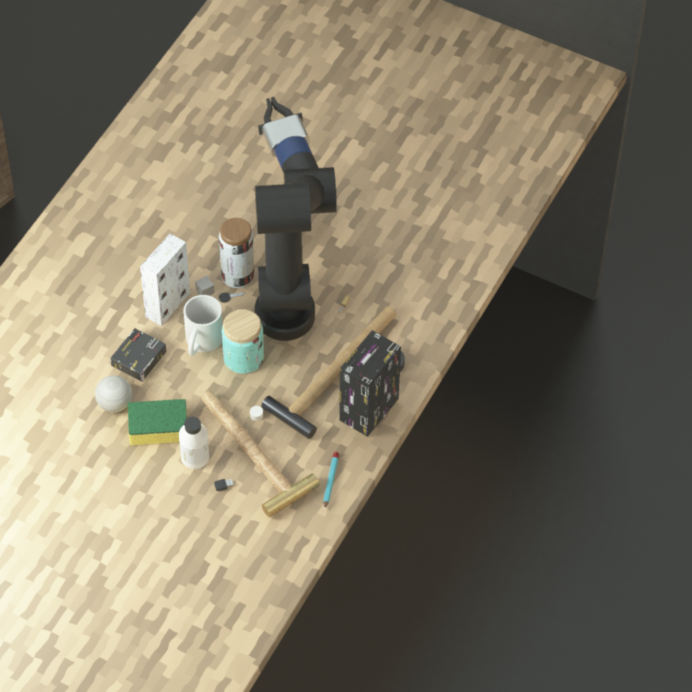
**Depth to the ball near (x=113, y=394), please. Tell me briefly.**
The ball near (x=113, y=394) is at a depth of 425 cm.

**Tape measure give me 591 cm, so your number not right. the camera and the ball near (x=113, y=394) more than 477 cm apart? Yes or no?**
yes

